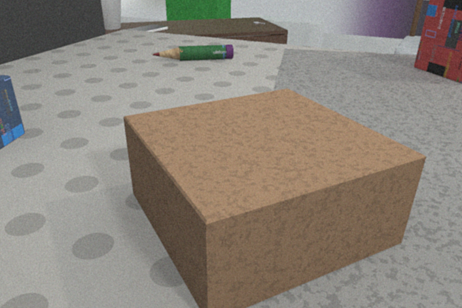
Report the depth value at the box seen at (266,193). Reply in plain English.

Approximately 14.2 centimetres.

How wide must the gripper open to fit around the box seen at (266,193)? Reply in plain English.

Probably around 11.7 centimetres.

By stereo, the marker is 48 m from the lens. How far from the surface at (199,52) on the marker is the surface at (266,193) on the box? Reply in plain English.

Around 37.6 centimetres, point to point.

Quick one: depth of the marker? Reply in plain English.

That 48 m doesn't fit this picture. I'd estimate 48.3 centimetres.

